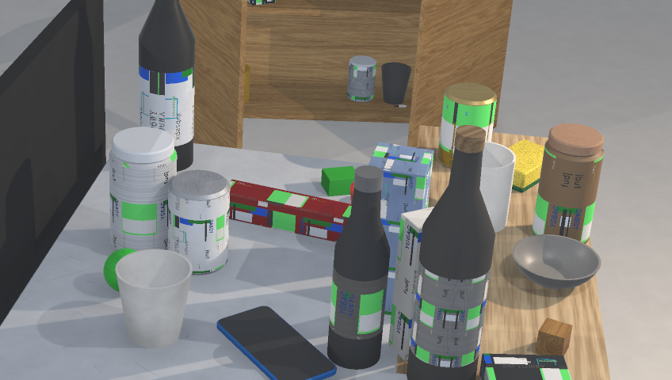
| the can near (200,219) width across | 0.07 metres |
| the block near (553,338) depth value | 1.53 metres |
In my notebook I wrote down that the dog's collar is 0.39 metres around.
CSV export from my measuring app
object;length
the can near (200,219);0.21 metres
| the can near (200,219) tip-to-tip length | 0.21 metres |
